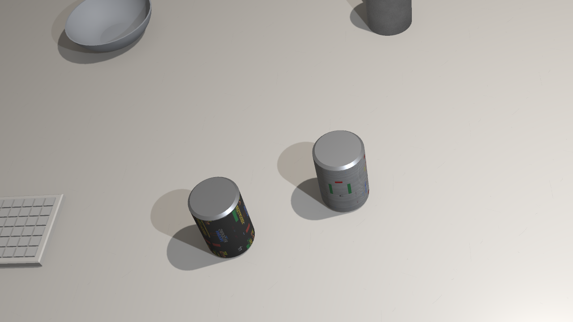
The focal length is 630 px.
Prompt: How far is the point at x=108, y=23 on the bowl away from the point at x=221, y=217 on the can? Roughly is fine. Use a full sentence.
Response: Measured in 3D, the distance from the point at x=108, y=23 on the bowl to the point at x=221, y=217 on the can is 68 cm.

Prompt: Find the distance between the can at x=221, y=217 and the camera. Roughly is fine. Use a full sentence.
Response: The depth of the can at x=221, y=217 is 84 cm.

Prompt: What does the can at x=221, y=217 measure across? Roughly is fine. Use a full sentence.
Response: The physical width of the can at x=221, y=217 comes out to 7 cm.

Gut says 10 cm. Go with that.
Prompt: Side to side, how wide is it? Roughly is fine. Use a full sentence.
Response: Width-wise, the can at x=221, y=217 comes in at 7 cm.

